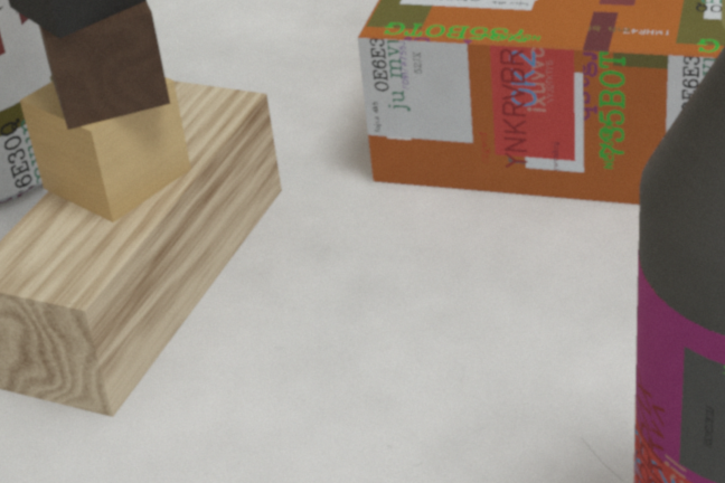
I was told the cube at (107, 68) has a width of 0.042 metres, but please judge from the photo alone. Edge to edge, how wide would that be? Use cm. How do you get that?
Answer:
Depth ~ 42.7 cm
Edge pixels: (53, 78), (159, 51)
Size in the image = sqrt((159 - 53)**2 + (78 - 51)**2) = 109 px
Focal length ~ 1370 px
True size = depth * size in the image / focal length = 42.7 * 109 / 1370 = 3.4 cm
